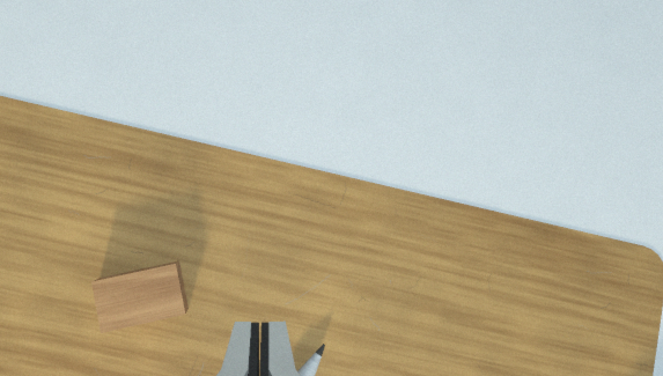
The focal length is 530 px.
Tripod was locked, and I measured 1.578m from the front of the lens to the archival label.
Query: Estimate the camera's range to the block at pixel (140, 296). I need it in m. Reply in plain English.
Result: The depth is 0.268m.
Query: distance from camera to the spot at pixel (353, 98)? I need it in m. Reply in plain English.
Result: The spot at pixel (353, 98) sits about 0.311m away.
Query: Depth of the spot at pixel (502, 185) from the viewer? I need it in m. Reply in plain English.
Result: Roughly 0.324m.
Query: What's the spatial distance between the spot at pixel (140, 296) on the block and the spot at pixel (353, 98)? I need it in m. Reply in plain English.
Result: That's roughly 0.161m.
